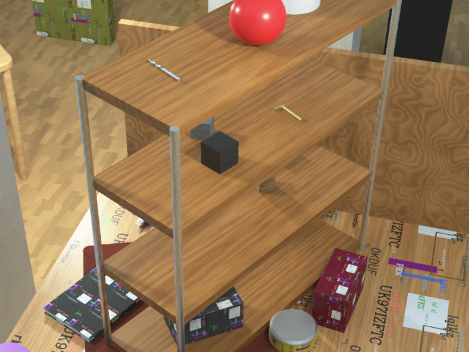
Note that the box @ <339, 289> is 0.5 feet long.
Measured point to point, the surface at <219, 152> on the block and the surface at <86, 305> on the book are 1.6 feet apart.
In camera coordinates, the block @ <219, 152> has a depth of 4.4 feet.
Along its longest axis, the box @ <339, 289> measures 0.5 feet.
